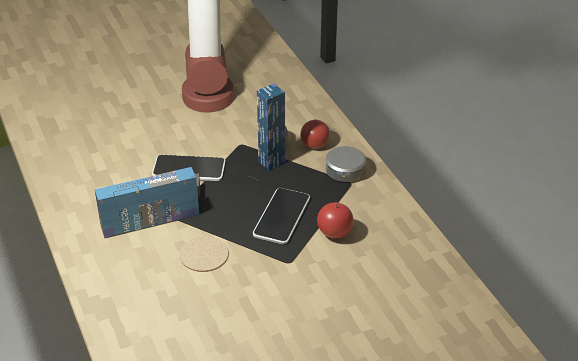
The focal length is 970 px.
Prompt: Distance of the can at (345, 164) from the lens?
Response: ~2.03m.

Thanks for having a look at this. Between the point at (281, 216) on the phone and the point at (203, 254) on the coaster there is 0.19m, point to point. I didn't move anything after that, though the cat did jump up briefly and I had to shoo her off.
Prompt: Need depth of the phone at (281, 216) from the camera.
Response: ~2.06m.

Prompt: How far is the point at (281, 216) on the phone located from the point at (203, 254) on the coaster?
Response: 0.19m.

